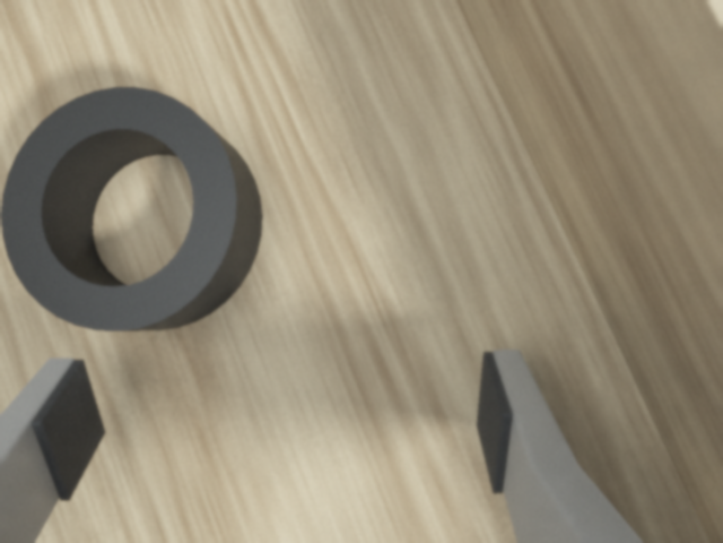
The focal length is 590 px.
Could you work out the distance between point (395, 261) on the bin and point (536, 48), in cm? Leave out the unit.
5.2
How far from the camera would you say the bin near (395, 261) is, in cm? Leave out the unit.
13
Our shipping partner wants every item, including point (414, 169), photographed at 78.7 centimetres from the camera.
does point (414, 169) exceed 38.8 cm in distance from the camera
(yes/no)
No
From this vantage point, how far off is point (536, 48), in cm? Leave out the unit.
9.9
